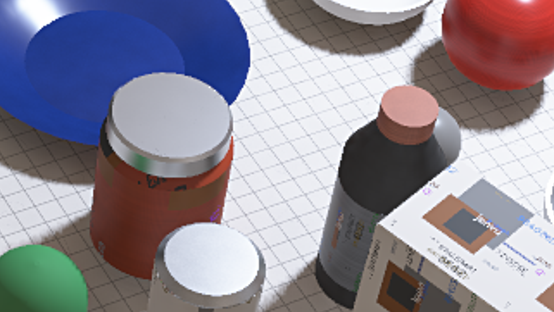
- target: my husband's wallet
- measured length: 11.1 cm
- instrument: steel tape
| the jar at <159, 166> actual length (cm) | 11.2 |
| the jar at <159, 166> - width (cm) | 6.9 |
